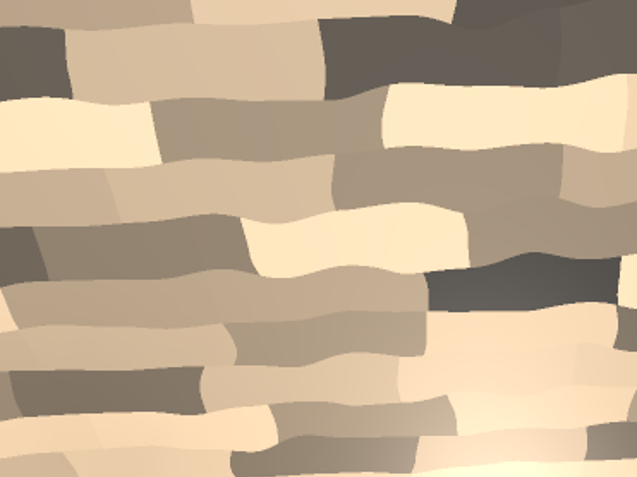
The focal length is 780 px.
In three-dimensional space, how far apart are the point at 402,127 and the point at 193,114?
2.8 cm
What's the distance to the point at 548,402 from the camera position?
13.3 cm
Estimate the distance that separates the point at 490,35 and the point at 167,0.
4 cm
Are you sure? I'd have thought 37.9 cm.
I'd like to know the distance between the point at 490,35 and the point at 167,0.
4 cm
